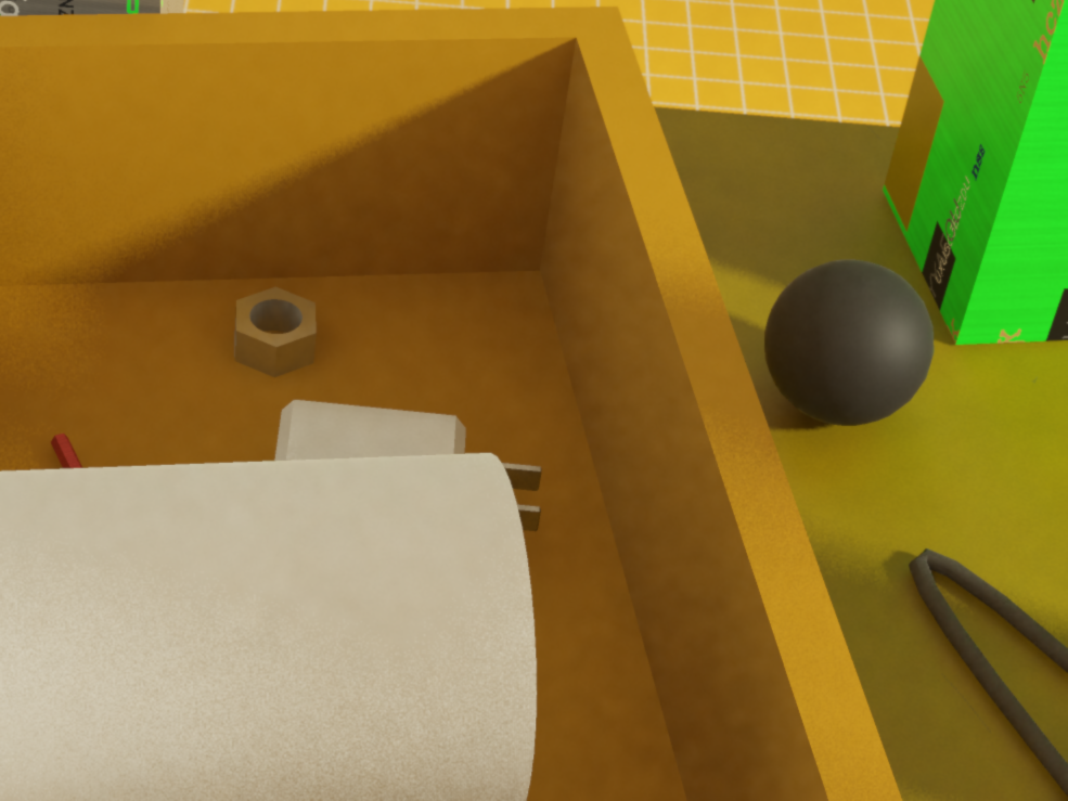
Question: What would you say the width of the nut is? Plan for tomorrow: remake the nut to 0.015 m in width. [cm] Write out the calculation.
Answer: Distance from the camera ≈ 58.3 cm
Edges: (235, 332), (316, 332)
Size in pixels = 316 - 235 = 81 px
Focal length ≈ 2420 px
True size = distance from the camera · size in pixels / focal length = 58.3 · 81 / 2420 = 2.0 cm
